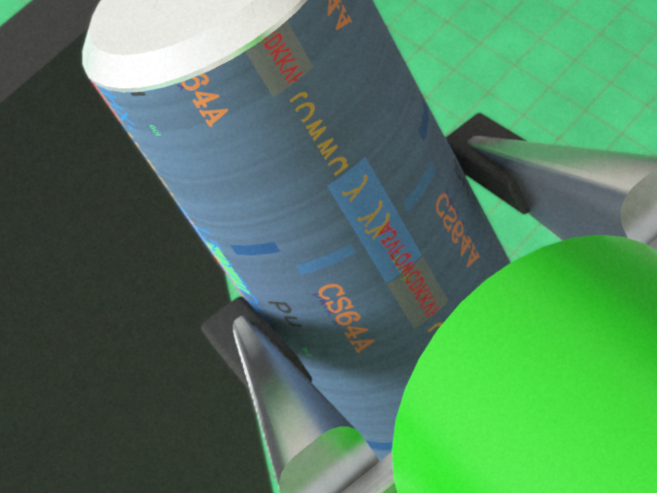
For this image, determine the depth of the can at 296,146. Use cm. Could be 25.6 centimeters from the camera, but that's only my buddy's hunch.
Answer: 24.8 centimeters
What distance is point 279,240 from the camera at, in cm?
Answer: 26.1 centimeters
